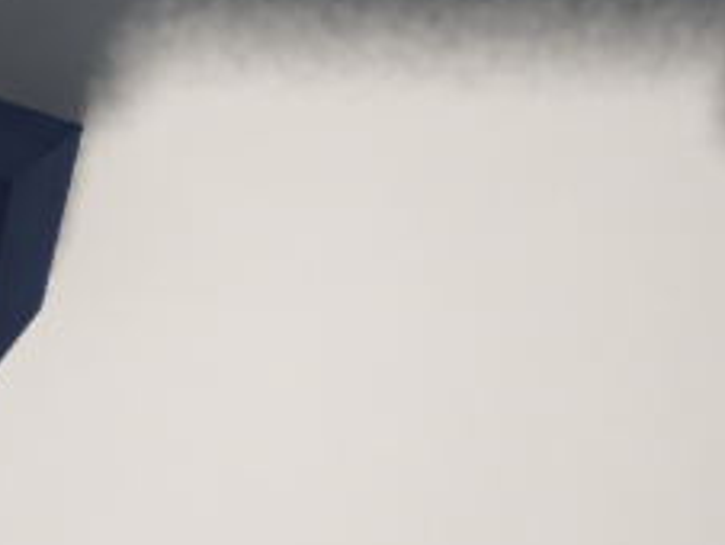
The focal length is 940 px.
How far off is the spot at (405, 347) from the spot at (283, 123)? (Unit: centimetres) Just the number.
5.1
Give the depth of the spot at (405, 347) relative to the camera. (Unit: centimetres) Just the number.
18.8
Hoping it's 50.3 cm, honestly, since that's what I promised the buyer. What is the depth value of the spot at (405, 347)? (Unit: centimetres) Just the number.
18.8
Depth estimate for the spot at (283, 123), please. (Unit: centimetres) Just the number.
17.1
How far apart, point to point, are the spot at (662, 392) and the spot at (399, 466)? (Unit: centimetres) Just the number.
5.5
